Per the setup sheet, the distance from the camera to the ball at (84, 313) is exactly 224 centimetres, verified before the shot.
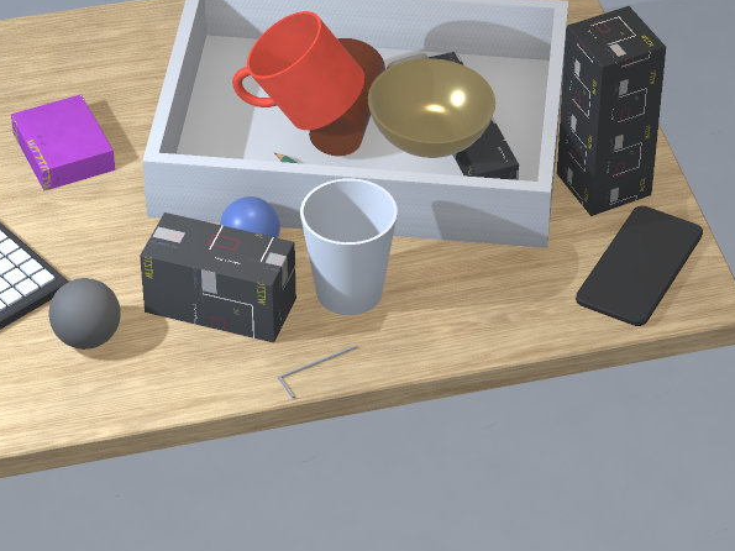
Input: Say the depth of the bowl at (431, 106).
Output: 245 centimetres
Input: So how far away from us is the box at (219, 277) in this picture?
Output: 225 centimetres
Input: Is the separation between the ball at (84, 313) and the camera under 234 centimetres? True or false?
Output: true
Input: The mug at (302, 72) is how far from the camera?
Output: 235 centimetres
